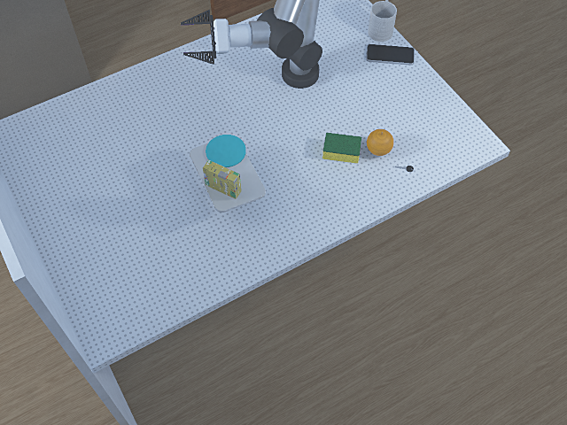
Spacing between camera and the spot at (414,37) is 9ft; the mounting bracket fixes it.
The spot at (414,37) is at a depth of 9ft.
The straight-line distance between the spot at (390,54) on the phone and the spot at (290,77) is 1ft.
